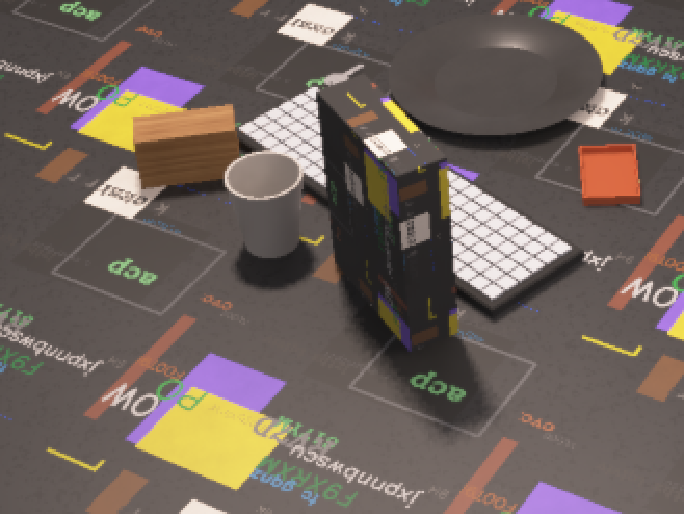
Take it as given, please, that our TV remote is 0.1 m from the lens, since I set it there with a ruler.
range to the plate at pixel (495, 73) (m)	2.34
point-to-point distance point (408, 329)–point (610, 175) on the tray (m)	0.34
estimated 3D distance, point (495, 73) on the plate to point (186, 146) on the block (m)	0.38
